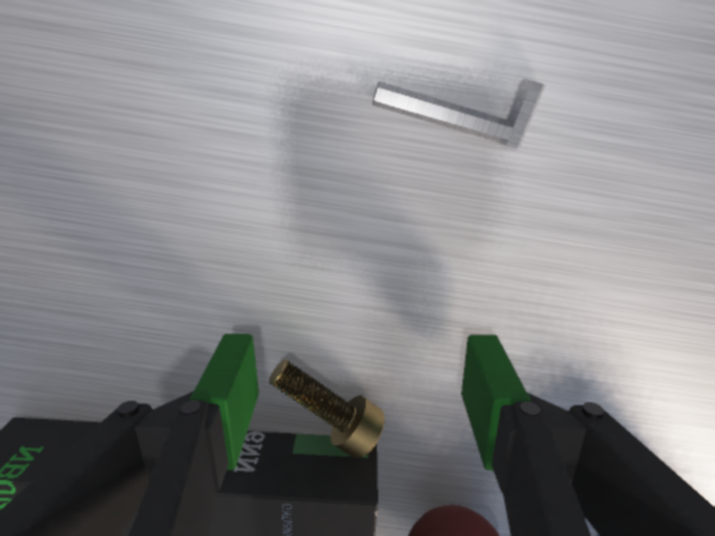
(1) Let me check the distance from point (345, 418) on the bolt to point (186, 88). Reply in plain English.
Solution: Roughly 11.2 cm.
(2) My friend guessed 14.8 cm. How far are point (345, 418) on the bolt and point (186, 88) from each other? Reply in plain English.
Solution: Straight line: 11.2 cm.
